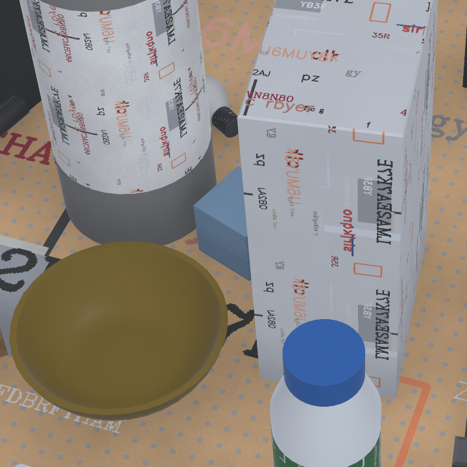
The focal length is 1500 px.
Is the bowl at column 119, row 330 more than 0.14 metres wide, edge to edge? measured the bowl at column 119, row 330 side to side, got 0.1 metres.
No

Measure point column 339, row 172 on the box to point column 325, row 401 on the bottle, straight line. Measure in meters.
0.09 metres

